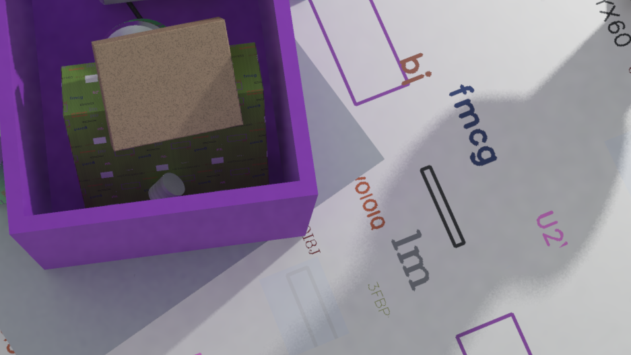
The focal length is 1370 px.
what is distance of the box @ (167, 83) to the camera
~119.5 centimeters.

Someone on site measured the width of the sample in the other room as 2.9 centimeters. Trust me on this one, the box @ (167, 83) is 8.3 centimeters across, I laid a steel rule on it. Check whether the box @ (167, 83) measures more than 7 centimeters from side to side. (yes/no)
Yes.

